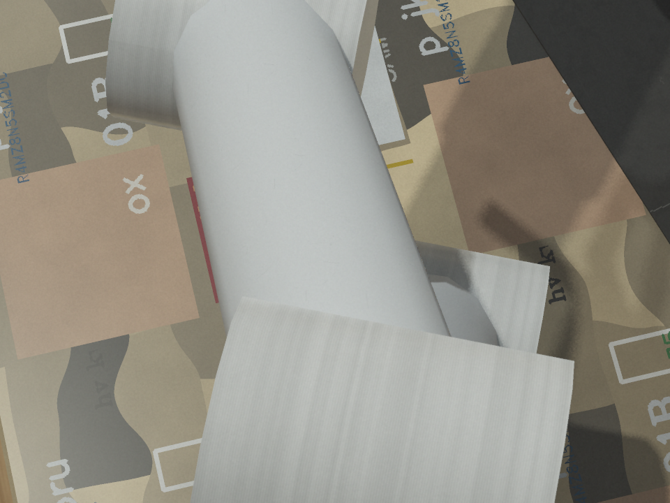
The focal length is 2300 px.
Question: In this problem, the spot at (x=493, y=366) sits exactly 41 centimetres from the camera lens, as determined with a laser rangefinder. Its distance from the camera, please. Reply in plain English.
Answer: The camera is 41 centimetres from the spot at (x=493, y=366).

